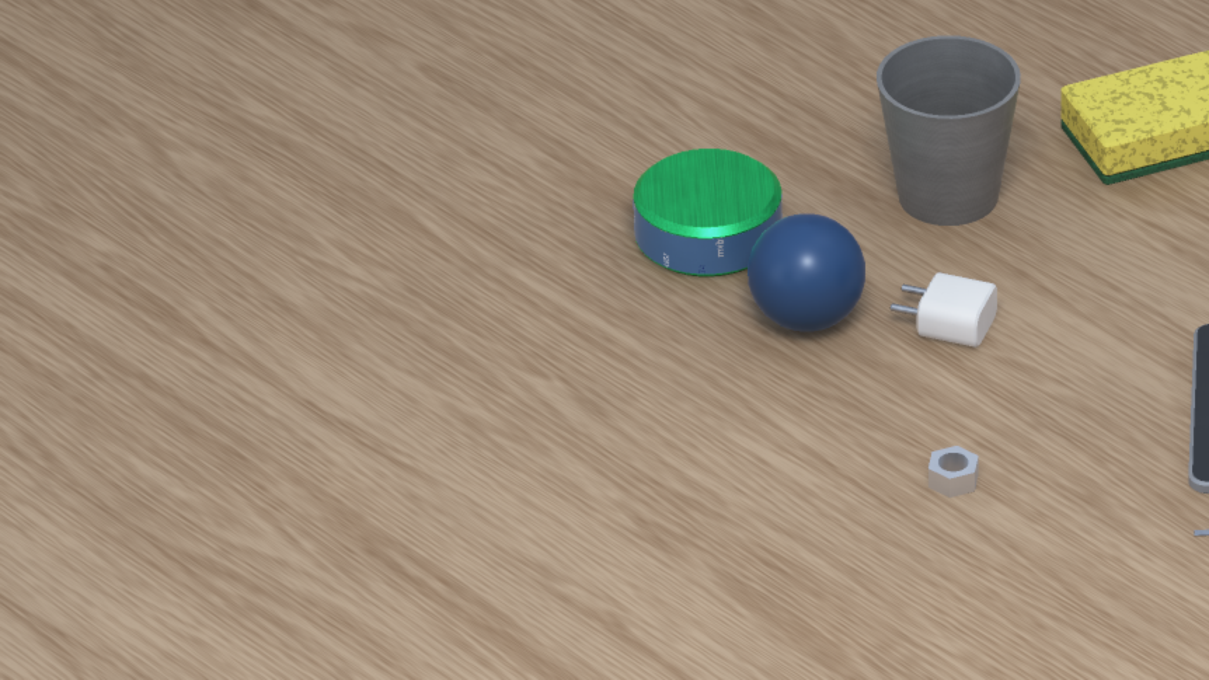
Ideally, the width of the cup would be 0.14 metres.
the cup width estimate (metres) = 0.07
